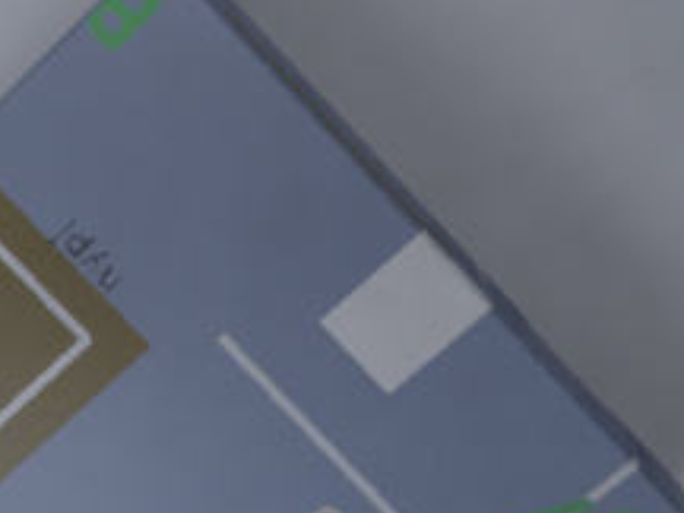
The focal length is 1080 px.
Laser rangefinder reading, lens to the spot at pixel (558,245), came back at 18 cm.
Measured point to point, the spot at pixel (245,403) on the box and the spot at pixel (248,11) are 6 cm apart.
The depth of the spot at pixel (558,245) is 18 cm.
